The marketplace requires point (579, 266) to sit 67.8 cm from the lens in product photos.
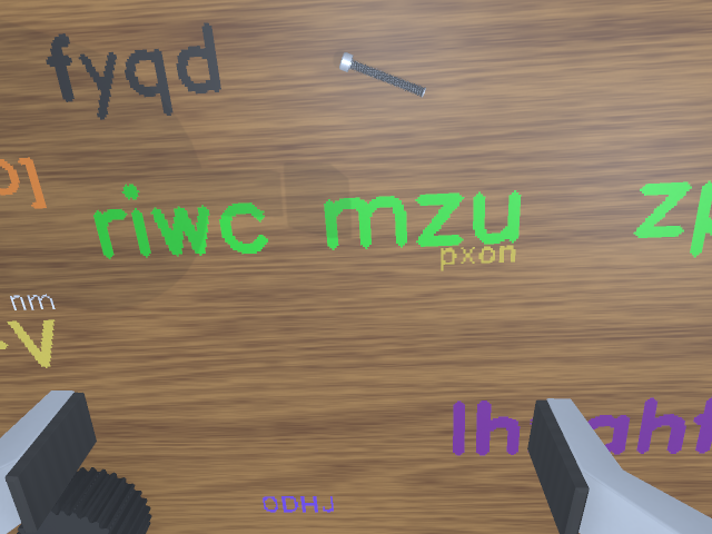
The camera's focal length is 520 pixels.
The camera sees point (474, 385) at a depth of 18.2 cm.
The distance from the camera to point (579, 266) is 16.3 cm.
